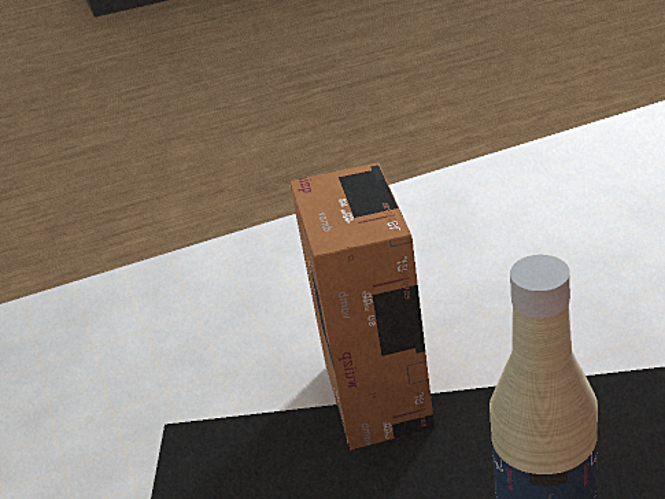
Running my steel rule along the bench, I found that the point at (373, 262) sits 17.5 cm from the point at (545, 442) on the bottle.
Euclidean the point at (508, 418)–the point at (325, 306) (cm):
16.7
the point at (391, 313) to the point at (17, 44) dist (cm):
323.1
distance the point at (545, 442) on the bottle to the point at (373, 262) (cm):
17.5
